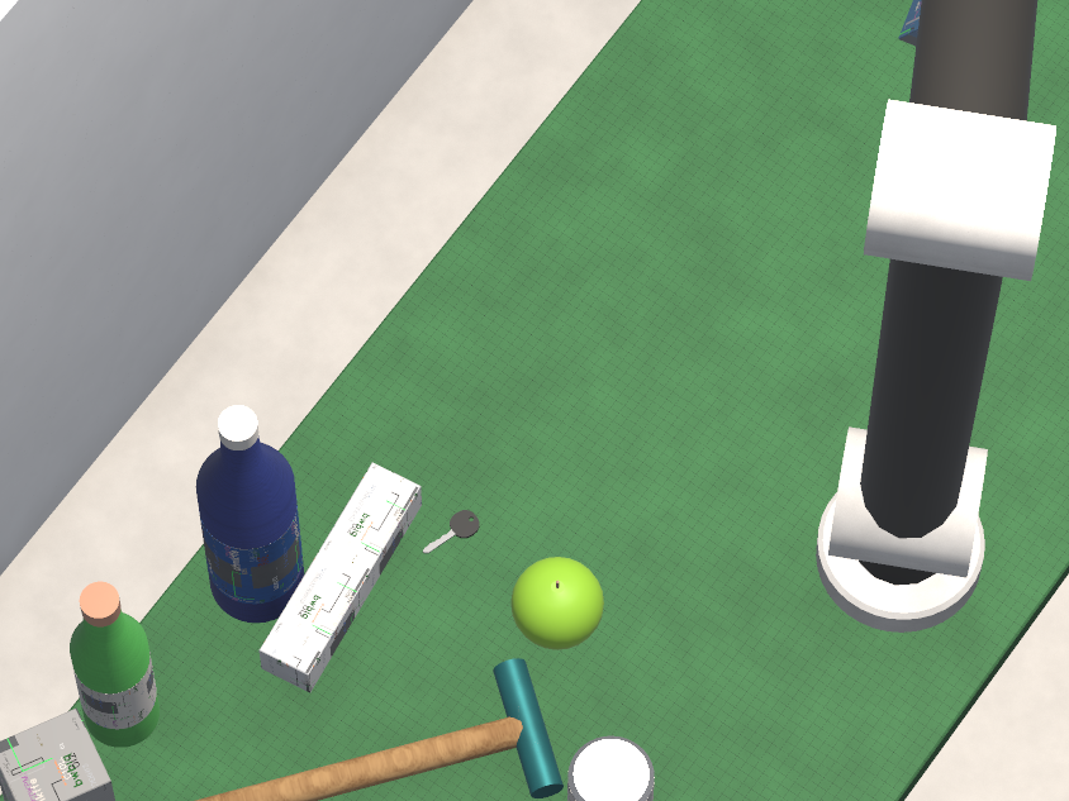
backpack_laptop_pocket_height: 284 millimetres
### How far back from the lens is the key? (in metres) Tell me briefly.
The camera is 4.13 m from the key.

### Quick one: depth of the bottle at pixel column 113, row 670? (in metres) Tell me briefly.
Somewhere near 3.91 m.

